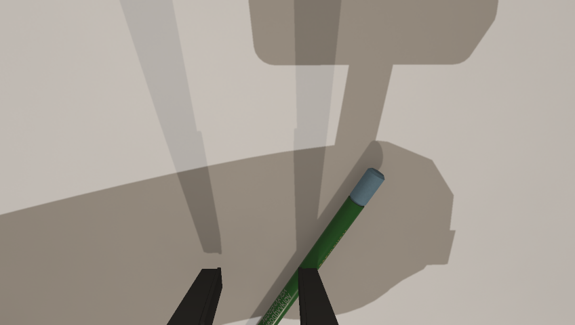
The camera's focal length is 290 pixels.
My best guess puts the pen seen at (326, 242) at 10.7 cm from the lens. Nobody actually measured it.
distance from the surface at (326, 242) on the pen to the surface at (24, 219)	12.5 cm
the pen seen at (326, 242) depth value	12 cm
